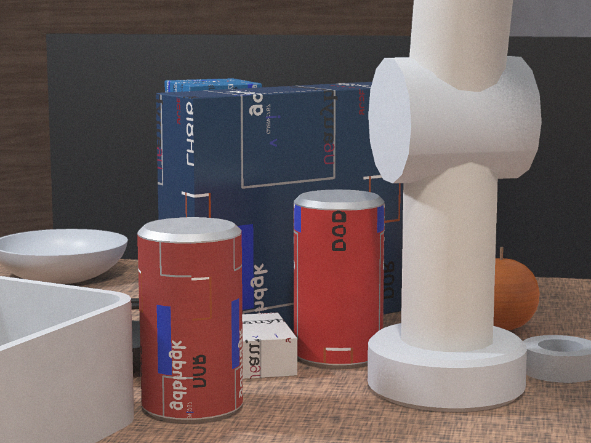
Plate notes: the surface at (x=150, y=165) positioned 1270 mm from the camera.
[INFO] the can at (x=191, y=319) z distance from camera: 640 mm
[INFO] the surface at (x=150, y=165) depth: 1270 mm
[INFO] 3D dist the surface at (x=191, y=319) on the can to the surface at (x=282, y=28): 3016 mm
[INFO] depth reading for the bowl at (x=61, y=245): 1027 mm
